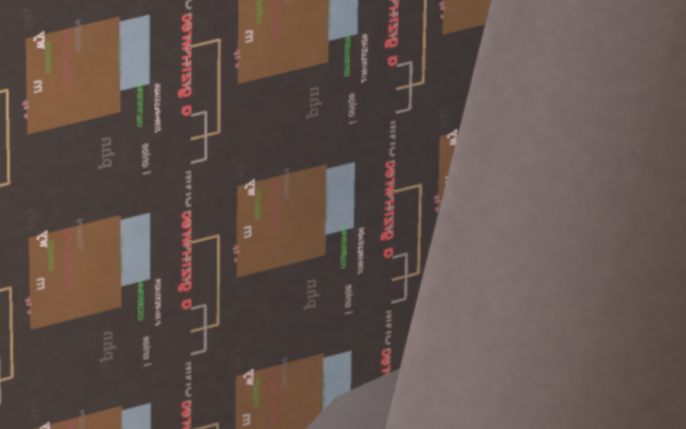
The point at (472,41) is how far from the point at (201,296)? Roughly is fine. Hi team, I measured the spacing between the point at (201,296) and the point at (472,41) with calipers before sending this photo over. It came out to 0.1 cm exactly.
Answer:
About 0.1m, going by the photo. Is 0.1 cm a typo?
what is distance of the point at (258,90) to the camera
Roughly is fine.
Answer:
about 1.4m
